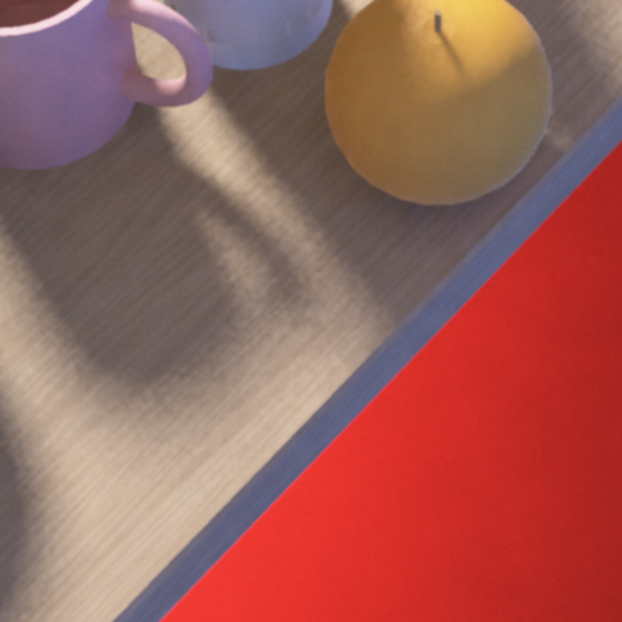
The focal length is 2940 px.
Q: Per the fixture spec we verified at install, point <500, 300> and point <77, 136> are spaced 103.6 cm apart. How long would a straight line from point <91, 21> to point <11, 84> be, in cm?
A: 4.8 cm.
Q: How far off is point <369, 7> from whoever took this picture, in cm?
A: 134.3 cm.
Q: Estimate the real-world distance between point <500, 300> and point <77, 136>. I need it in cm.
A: 103.6 cm.
